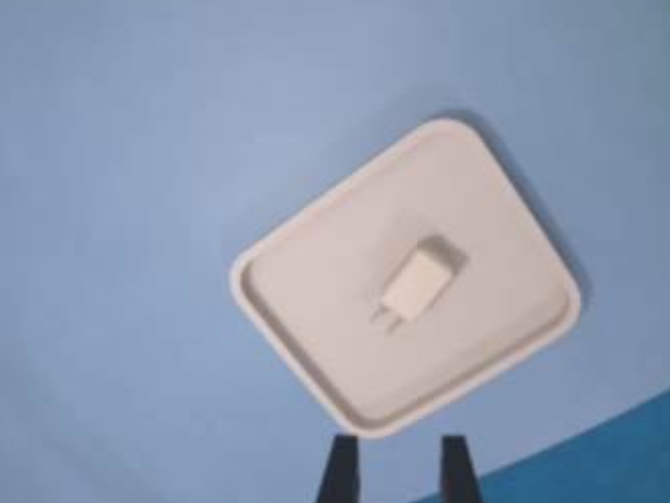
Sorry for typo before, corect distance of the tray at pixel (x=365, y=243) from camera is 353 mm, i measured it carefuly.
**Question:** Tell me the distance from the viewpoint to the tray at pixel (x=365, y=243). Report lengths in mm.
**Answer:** 353 mm

